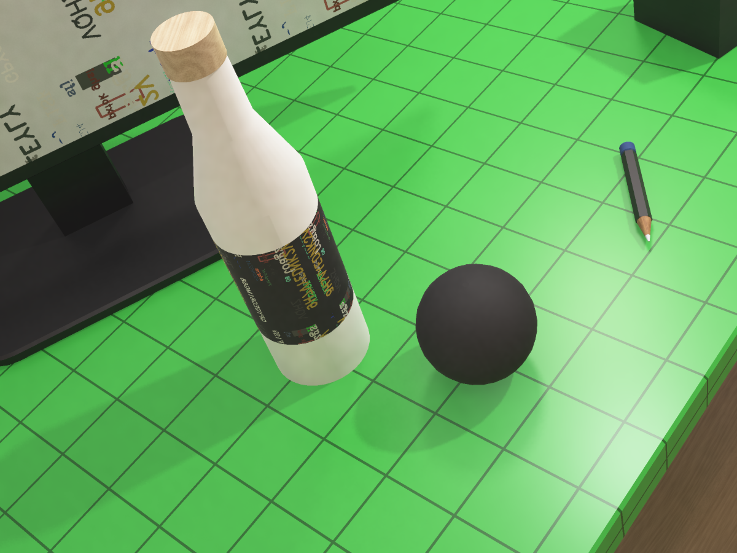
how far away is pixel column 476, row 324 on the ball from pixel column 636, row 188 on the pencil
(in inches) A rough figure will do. roughly 7in
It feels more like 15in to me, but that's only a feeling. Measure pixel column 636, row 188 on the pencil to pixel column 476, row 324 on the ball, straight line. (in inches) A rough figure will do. roughly 7in
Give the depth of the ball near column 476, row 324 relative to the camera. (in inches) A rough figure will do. roughly 20in
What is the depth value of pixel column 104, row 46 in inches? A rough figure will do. roughly 25in
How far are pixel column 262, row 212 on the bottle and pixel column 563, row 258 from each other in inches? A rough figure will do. roughly 8in
